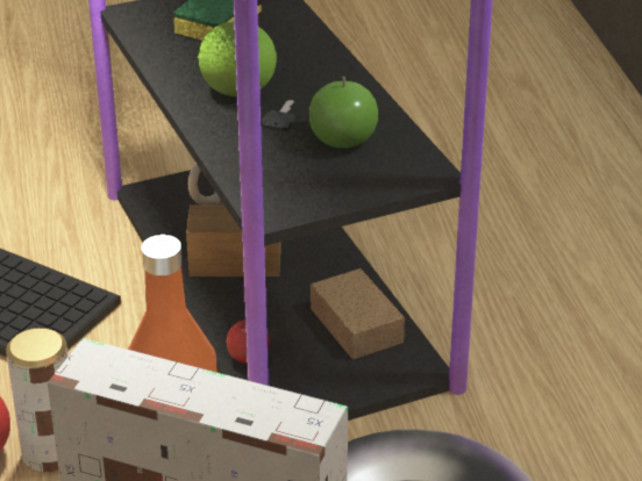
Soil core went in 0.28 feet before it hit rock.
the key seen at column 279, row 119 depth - 5 feet.
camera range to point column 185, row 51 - 5 feet.
